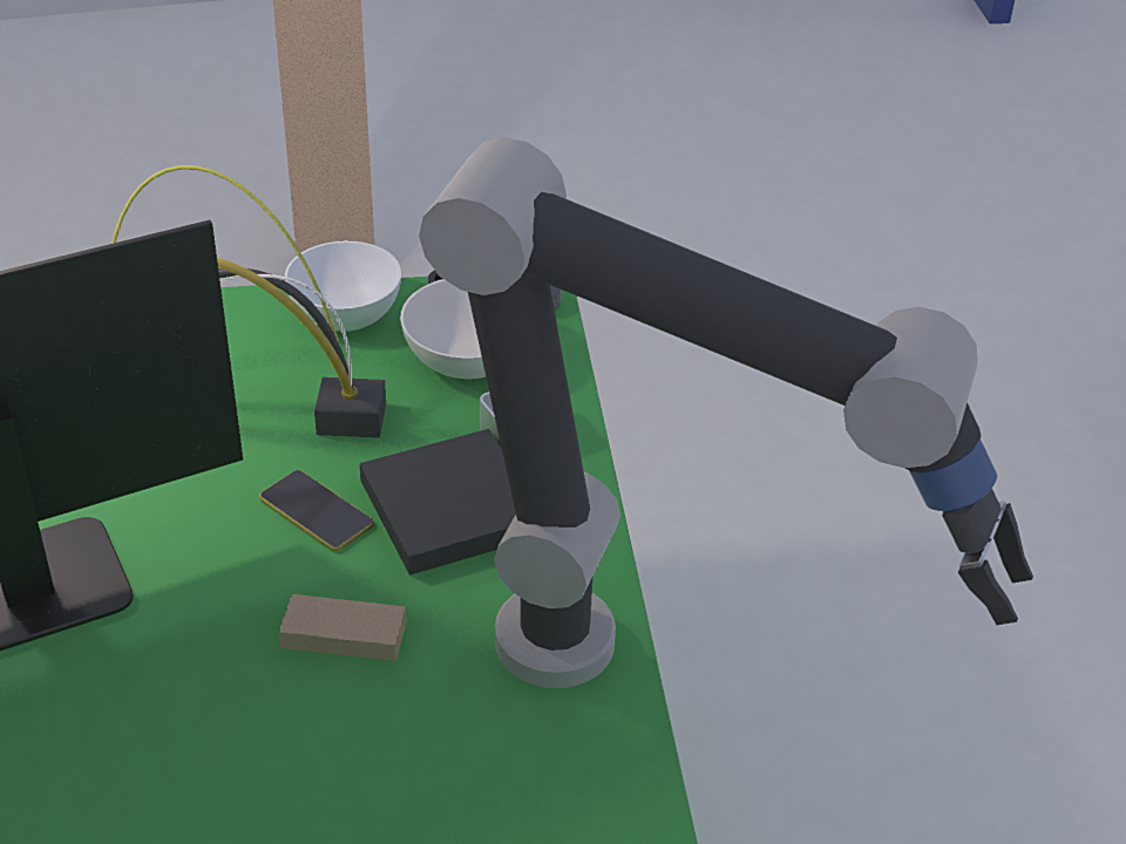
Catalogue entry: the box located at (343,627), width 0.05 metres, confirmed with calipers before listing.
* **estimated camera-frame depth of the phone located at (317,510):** 1.67 metres
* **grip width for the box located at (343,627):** 0.05 metres
